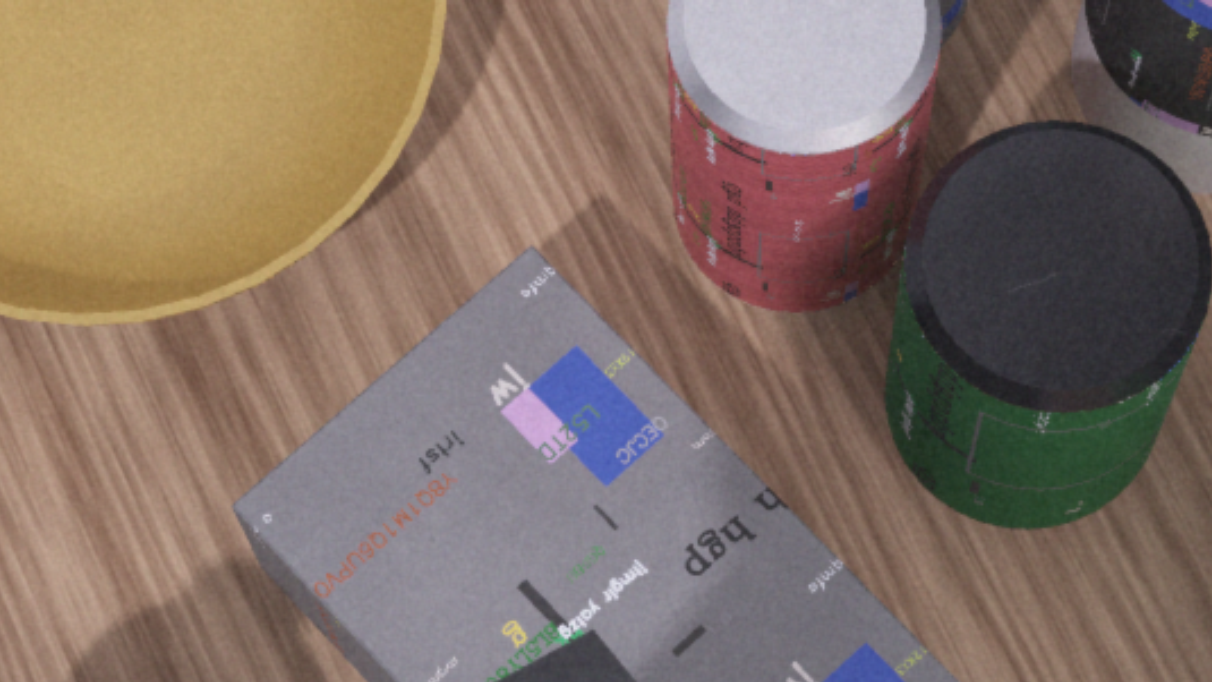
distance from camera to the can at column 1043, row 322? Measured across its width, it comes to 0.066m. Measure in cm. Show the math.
True span = 6.6 cm (given)
Edge pixels: (900, 289), (1186, 360)
Apparent span = √((1186 - 900)² + (360 - 289)²) = 295 px
Focal length ≈ 3490 px
Distance from the camera = focal length × true span / apparent span = 3490 × 6.6 / 295 = 78.1 cm
